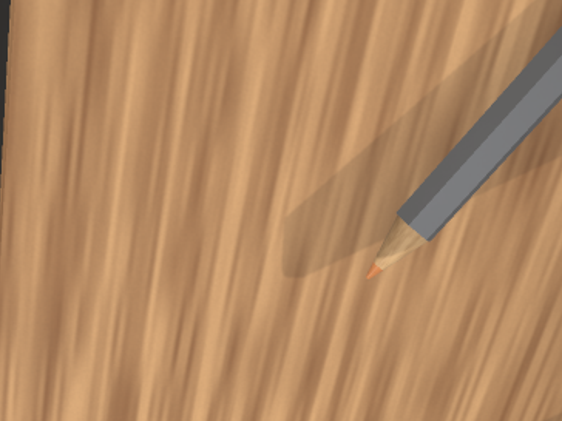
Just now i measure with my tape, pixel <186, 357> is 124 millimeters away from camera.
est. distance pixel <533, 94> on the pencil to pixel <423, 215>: 32 millimeters.
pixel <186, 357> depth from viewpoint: 124 millimeters.
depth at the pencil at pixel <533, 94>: 96 millimeters.
